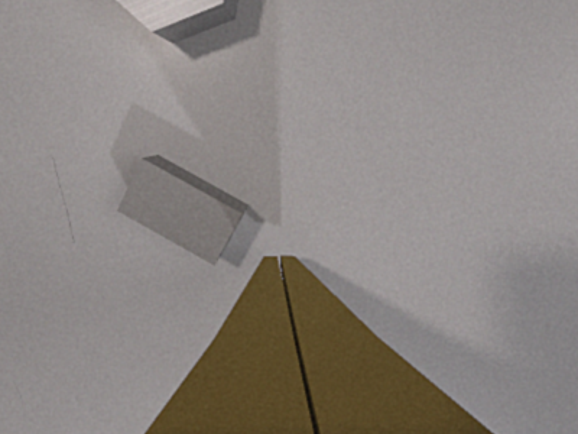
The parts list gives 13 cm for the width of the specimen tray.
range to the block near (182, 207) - 14 cm.
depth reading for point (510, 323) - 16 cm.
